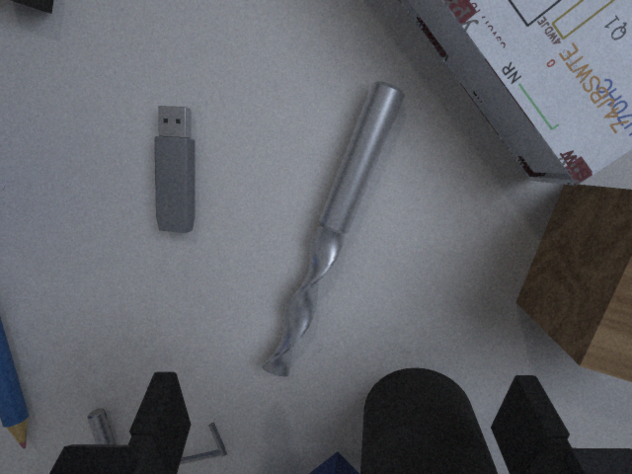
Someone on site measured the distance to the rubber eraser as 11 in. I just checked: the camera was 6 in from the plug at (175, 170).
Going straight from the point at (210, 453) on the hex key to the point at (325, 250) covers 4.7 in.
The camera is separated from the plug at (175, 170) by 6 in.
